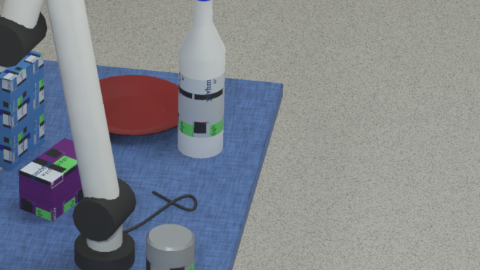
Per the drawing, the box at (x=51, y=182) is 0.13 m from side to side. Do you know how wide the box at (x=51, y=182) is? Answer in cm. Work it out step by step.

Real size = 13.0 cm (from the question)
There's nothing to calculate: the width is 13.0 cm.
